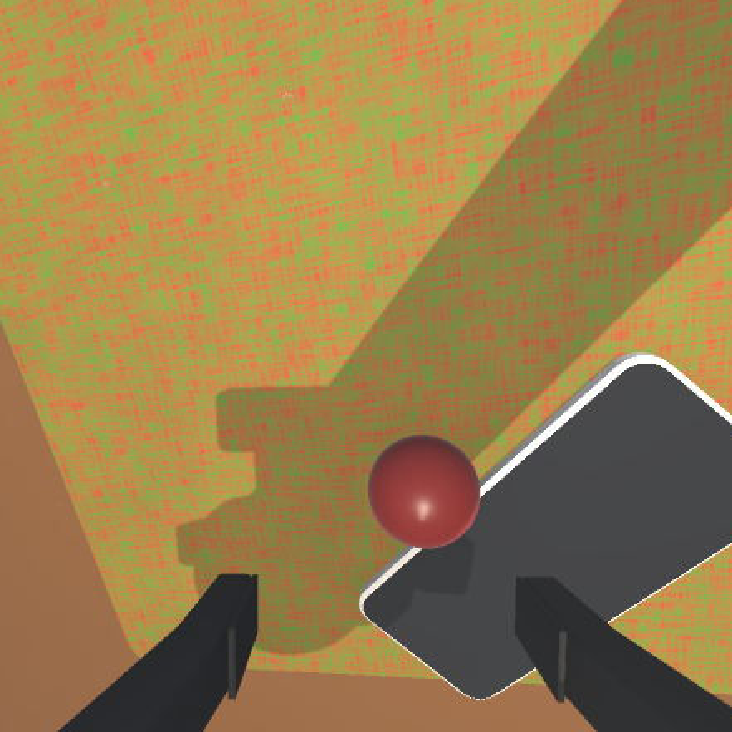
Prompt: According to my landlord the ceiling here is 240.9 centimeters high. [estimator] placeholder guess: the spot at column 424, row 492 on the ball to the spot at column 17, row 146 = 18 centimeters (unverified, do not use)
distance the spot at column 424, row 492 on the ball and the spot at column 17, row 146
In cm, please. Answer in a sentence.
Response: The 3D distance between the spot at column 424, row 492 on the ball and the spot at column 17, row 146 comes to 20.1 centimeters.

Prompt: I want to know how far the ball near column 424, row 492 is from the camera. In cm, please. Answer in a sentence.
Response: The distance from the camera to the ball near column 424, row 492 is 13.7 centimeters.

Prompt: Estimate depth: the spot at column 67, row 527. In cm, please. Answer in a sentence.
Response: In camera coordinates, the spot at column 67, row 527 has a depth of 21.7 centimeters.

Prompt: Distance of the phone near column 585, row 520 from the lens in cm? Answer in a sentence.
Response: The phone near column 585, row 520 sits 16.2 centimeters from the camera.

